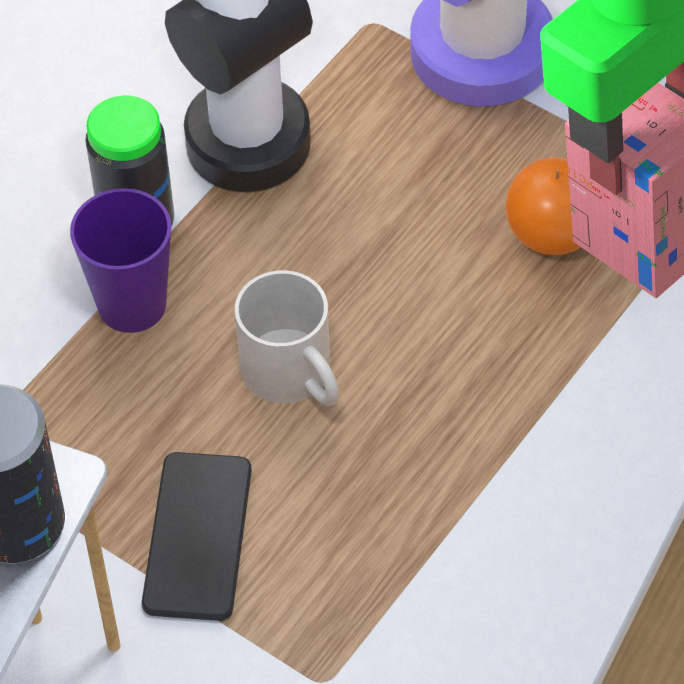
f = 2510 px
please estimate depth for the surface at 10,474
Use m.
1.57 m
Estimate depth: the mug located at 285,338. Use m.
2.02 m
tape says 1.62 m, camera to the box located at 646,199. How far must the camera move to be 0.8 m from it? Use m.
0.82 m
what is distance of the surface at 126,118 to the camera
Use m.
2 m
